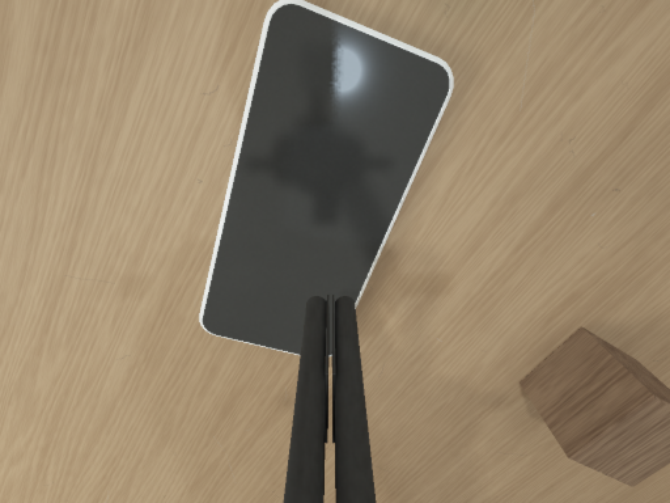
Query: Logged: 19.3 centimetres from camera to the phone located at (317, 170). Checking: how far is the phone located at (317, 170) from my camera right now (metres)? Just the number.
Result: 0.193
